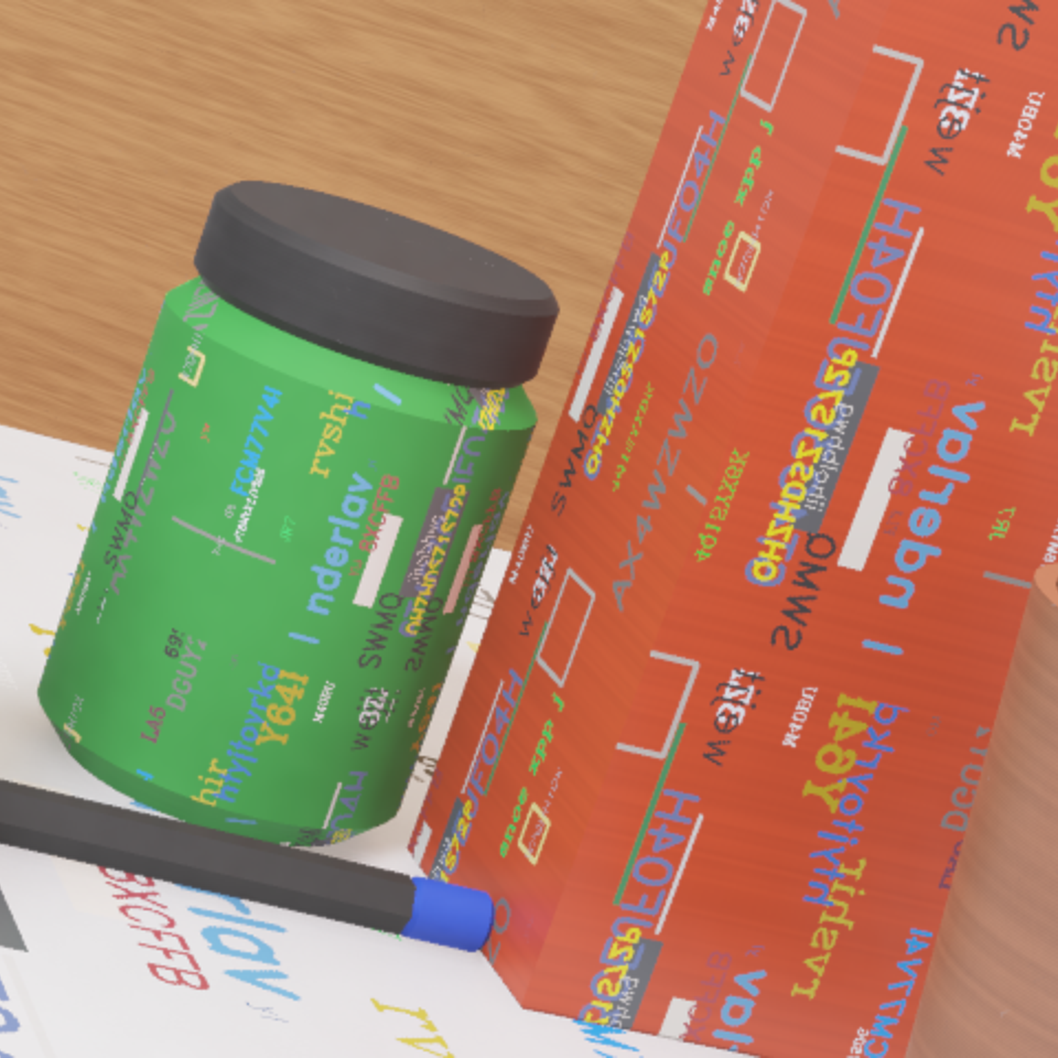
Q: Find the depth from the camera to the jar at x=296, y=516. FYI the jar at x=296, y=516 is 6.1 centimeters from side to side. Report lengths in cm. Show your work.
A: Real size = 6.1 cm, as given
Edge pixels: (113, 458), (479, 580)
Size in the image = √((479 − 113)² + (580 − 458)²) = 386 px
Focal length ≈ 3840 px
Depth = focal length × real size ÷ size in the image = 3840 × 6.1 ÷ 386 = 60.7 cm
